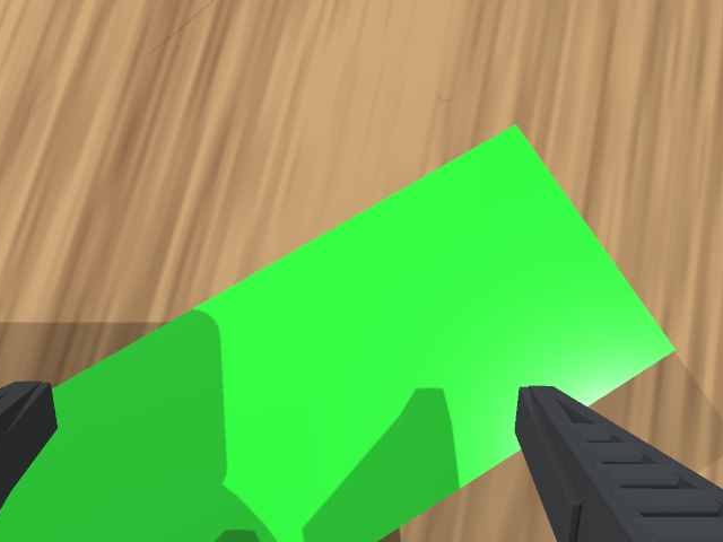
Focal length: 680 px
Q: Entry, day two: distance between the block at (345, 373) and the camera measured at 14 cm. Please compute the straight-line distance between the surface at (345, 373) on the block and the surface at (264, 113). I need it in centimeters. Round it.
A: 8 cm
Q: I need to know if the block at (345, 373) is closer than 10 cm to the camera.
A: No
